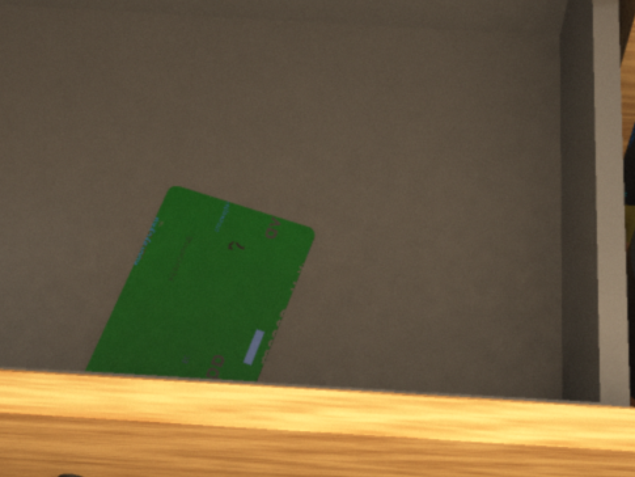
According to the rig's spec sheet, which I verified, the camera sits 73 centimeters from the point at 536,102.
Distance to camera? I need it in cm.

73 cm

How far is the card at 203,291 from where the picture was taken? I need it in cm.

About 68.6 cm

